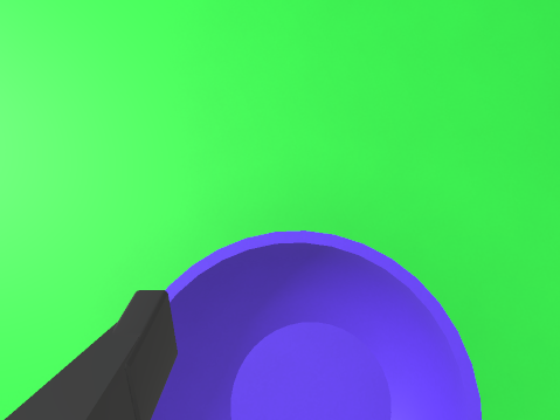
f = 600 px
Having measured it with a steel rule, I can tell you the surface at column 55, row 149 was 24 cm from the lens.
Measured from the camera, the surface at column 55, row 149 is 24 cm away.
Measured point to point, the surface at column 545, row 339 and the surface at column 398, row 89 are 10 cm apart.
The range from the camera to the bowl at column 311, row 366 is 20 cm.
